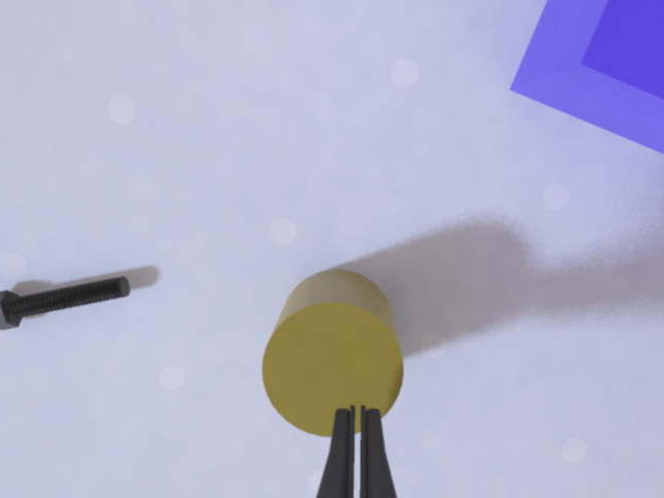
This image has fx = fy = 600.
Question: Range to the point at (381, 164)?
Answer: ~5.4 in

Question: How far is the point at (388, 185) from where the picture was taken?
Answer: ~5.4 in

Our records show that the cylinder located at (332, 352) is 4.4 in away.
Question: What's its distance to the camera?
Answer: 4.4 in

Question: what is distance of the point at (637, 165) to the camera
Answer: ~5.3 in

